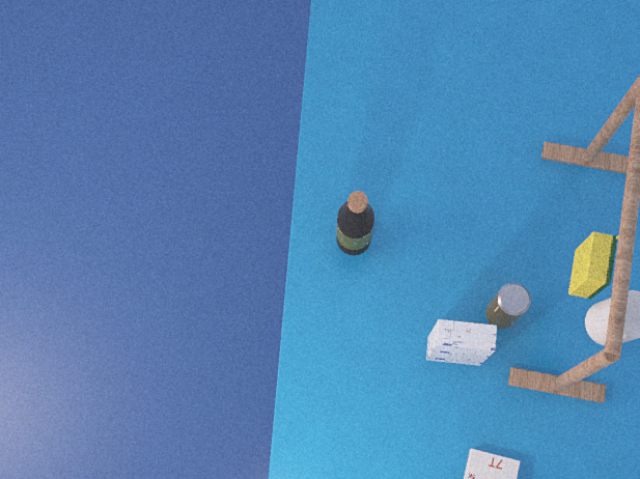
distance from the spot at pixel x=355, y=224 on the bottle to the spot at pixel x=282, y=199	3 ft
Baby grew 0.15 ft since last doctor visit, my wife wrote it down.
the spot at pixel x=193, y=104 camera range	8 ft
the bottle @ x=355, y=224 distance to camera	6 ft
